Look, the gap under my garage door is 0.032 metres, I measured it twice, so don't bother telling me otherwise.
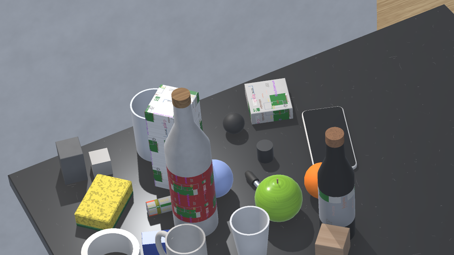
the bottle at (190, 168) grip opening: 0.07 metres.
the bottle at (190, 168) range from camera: 2.54 metres.
